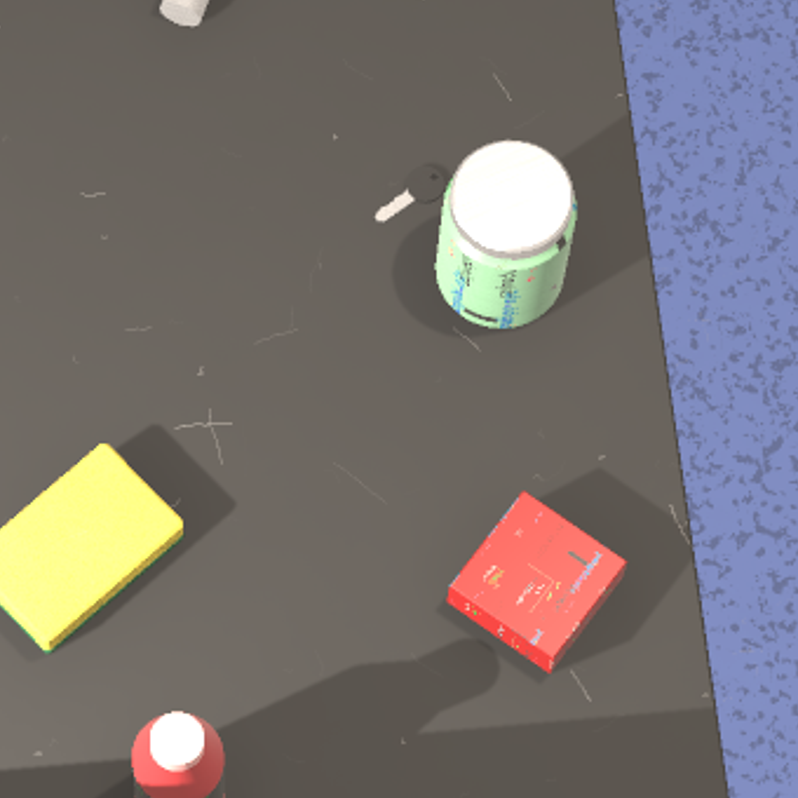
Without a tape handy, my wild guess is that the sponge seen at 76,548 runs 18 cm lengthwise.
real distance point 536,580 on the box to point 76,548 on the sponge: 27 cm
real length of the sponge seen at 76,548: 11 cm
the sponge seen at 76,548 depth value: 218 cm
